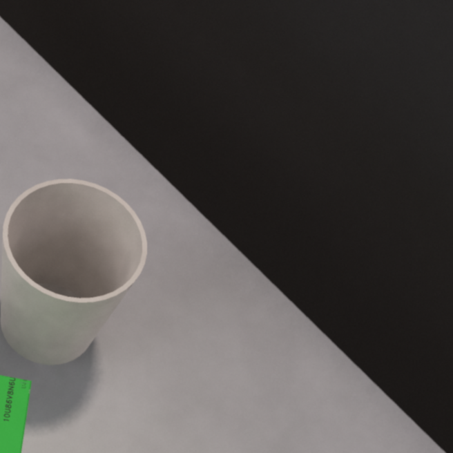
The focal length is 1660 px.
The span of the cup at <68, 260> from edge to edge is 8 cm.
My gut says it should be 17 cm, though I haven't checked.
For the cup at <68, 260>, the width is 8 cm.
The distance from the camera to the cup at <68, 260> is 108 cm.
